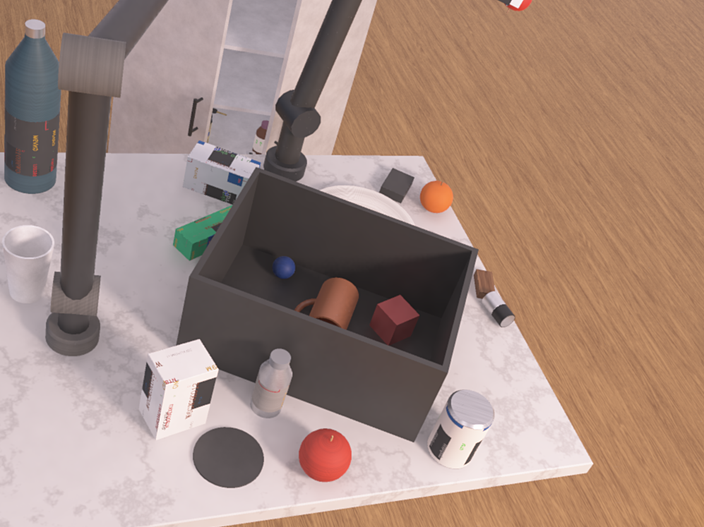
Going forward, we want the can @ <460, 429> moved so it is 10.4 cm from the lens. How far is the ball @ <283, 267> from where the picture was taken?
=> 165 cm
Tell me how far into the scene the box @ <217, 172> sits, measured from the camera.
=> 175.3 cm
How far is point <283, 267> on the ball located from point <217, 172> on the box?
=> 23.9 cm
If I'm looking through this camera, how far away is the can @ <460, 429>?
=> 140.5 cm
